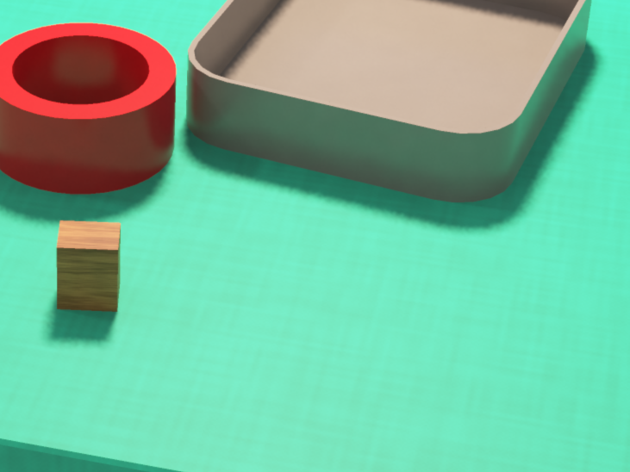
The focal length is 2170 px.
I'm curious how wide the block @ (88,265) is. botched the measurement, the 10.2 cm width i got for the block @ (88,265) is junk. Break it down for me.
Depth ≈ 107.4 cm
Edge pixels: (57, 265), (119, 267)
Span in the image = √((119 − 57)² + (267 − 265)²) = 62 px
Physical span = depth × span in the image / focal length = 107.4 × 62 / 2170 = 3.1 cm
